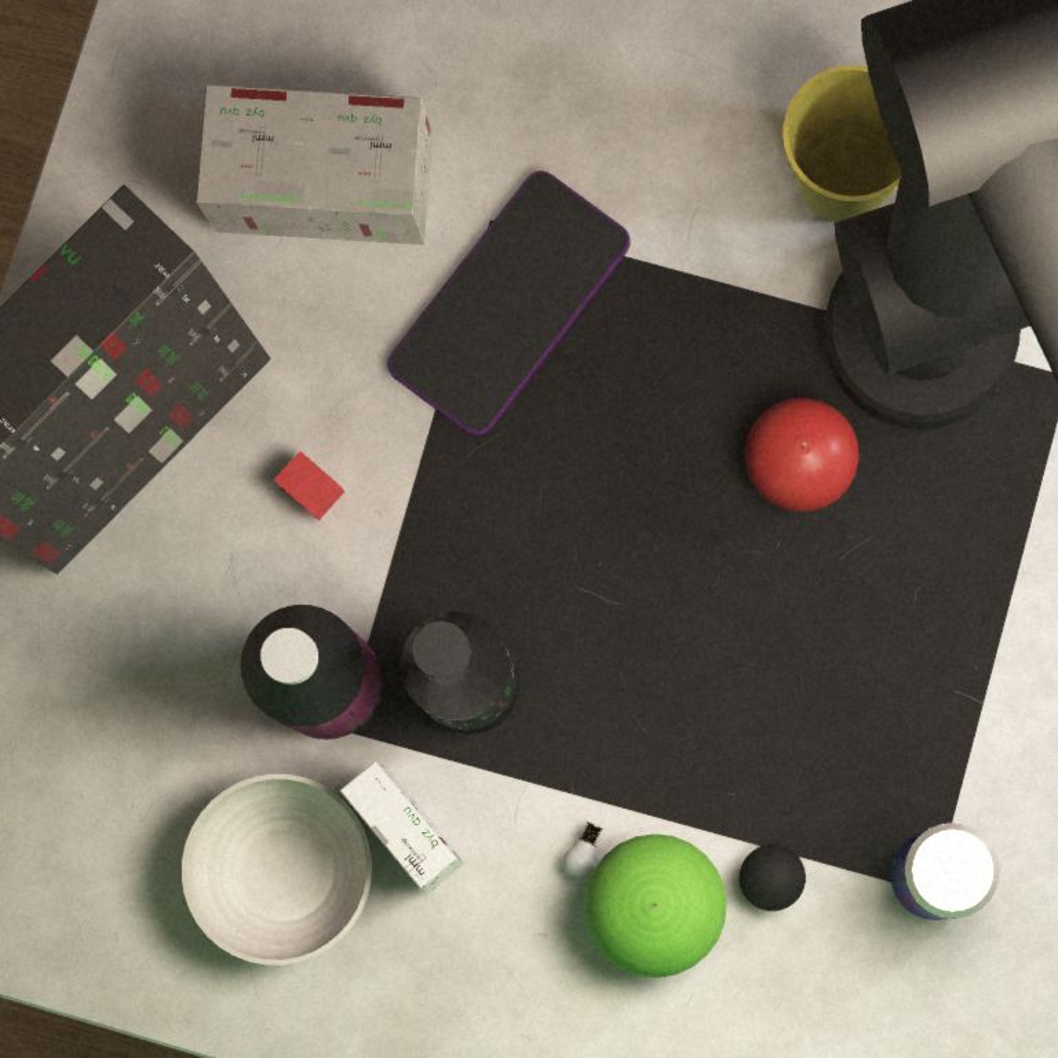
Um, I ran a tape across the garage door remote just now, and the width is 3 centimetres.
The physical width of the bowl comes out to 11 centimetres.
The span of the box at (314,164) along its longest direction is 13 centimetres.
